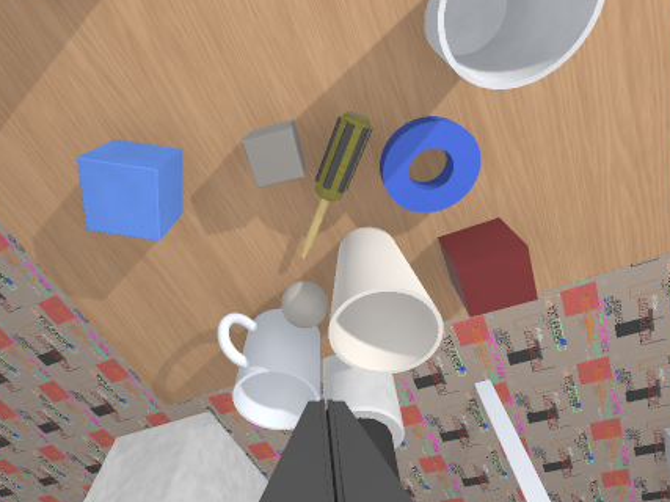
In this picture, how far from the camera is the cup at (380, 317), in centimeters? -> 31 cm
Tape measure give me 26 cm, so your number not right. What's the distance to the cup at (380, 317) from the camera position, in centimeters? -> 26 cm
